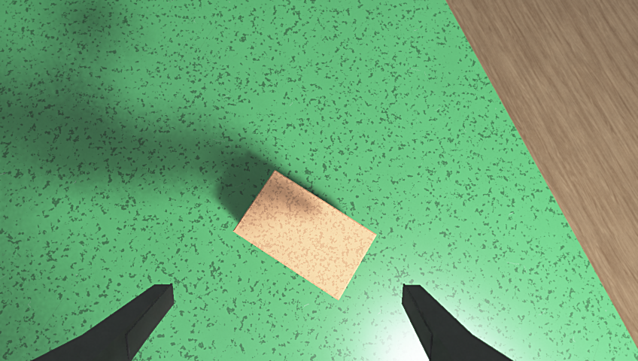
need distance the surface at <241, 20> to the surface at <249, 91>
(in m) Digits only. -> 0.073
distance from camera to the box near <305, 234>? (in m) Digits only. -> 0.197
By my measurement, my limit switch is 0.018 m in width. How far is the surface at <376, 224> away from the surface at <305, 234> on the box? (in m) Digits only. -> 0.079
